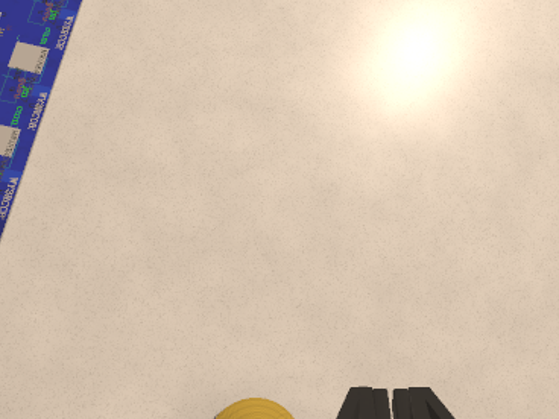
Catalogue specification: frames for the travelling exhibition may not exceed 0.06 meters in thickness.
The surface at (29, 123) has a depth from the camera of 1.29 meters.
